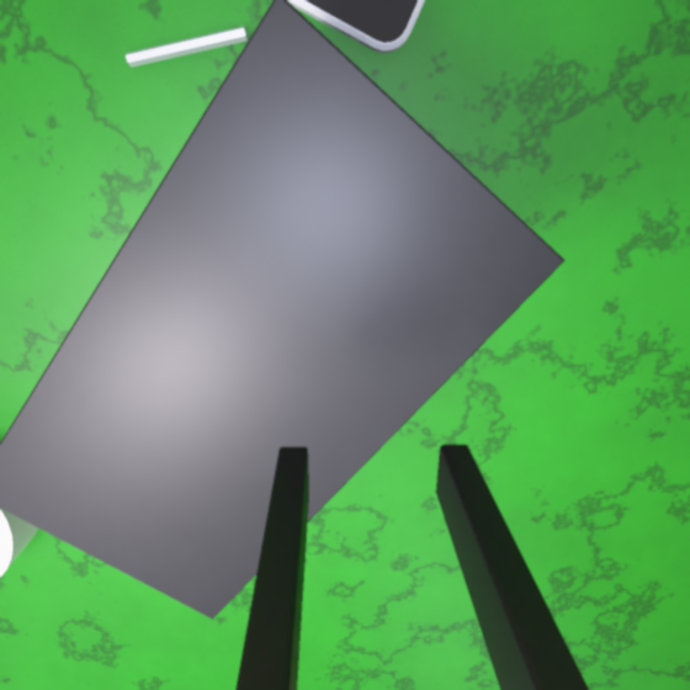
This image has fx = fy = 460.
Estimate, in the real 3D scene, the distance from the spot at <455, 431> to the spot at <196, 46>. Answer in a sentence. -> The vector from the spot at <455, 431> to the spot at <196, 46> has a length of 202 mm.
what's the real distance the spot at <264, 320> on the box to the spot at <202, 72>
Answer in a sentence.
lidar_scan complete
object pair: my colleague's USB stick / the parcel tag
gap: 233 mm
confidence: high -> The Euclidean distance from the spot at <264, 320> on the box to the spot at <202, 72> measures 106 mm.
